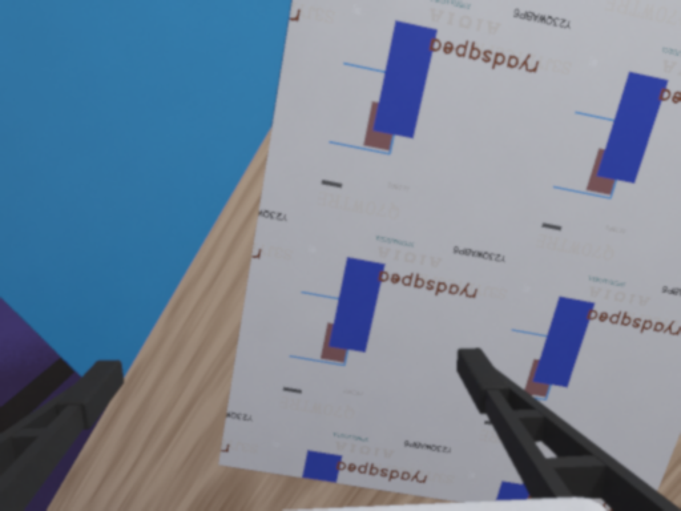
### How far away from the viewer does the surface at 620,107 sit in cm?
20 centimeters

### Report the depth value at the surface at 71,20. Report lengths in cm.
18.9 centimeters

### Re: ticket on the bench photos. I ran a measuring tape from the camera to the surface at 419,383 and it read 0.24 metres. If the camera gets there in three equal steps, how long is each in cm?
8 centimeters

